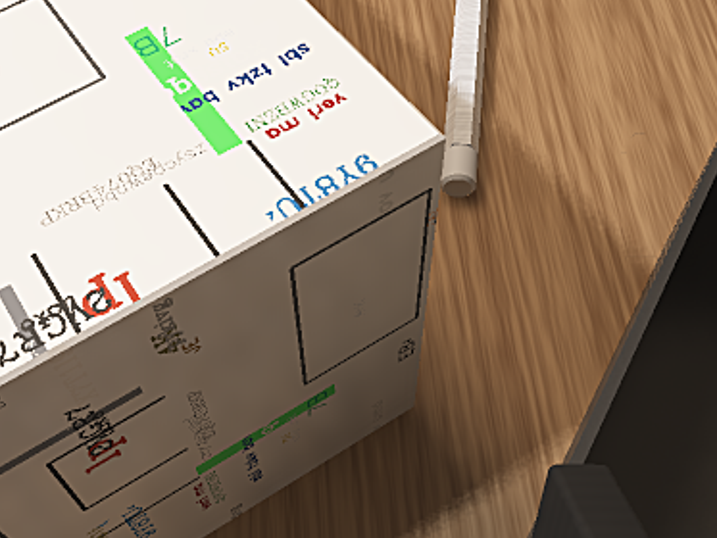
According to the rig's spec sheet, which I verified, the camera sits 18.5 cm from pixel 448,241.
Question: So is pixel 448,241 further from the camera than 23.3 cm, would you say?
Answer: no

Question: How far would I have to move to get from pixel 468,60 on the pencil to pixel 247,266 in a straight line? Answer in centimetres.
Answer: 12

